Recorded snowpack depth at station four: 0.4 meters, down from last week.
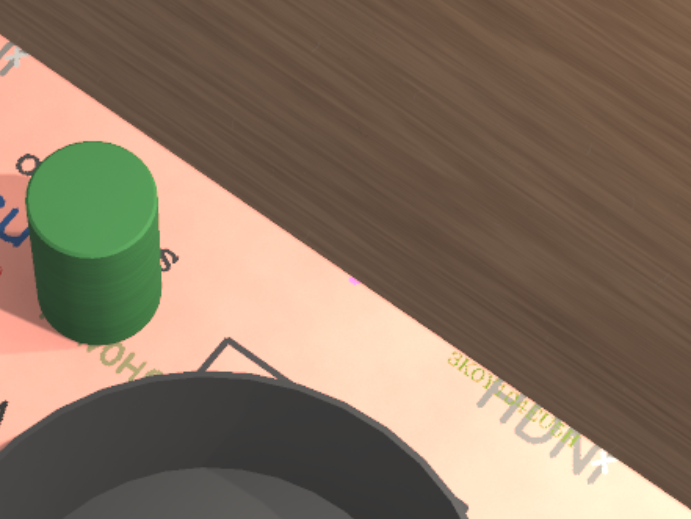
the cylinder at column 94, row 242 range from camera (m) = 1.2
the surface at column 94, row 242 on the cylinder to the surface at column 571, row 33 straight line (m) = 0.5
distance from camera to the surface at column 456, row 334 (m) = 2
